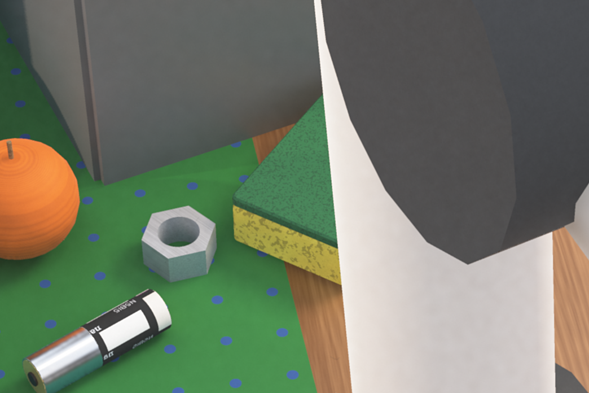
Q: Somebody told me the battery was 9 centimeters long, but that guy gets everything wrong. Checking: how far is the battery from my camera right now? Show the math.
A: True size ~ 7.3 cm
Endpoints: (28, 381), (165, 304)
Size in pixels = sqrt((165 - 28)**2 + (381 - 304)**2) = 157 px
Focal length ~ 2030 px
Distance from the camera = focal length * true size / size in pixels = 2030 * 7.3 / 157 = 94.4 cm
